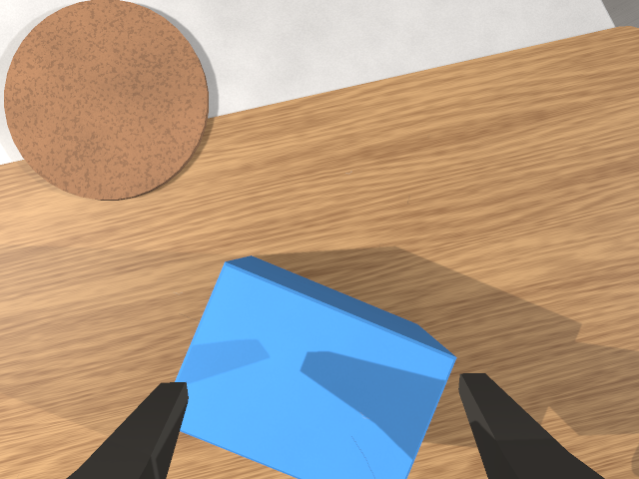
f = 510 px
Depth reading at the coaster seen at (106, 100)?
About 0.238 metres
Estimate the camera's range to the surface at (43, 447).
About 0.242 metres
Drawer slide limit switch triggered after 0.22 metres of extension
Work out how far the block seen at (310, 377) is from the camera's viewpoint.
About 0.172 metres
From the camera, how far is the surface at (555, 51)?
About 0.243 metres
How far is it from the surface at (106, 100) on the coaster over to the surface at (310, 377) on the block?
About 0.161 metres
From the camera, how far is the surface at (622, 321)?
About 0.243 metres
